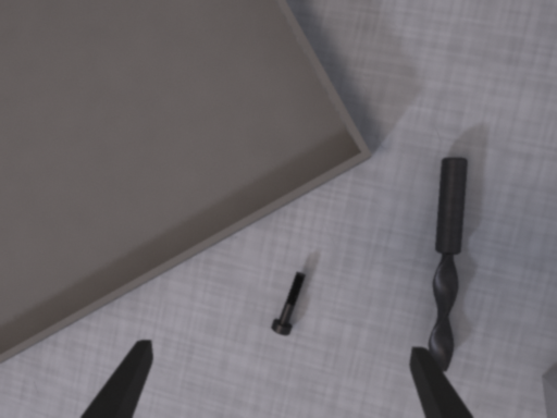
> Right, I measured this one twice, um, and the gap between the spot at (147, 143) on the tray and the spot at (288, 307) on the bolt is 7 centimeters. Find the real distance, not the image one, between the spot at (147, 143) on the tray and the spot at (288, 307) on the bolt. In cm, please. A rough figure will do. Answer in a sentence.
It comes to 7 centimeters.
